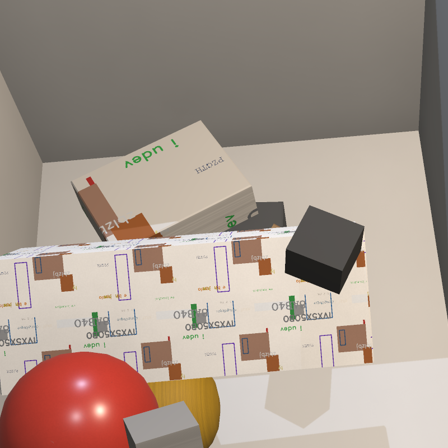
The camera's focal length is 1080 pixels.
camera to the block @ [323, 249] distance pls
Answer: 53.4 centimetres.
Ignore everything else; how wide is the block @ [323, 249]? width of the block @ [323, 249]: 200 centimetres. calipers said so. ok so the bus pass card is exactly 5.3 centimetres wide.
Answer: It looks closer to 3.5 centimetres, so I'd double-check that 200 centimetres.
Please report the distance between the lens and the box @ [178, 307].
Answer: 55.9 centimetres.
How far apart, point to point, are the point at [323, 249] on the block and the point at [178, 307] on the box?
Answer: 8.6 centimetres.
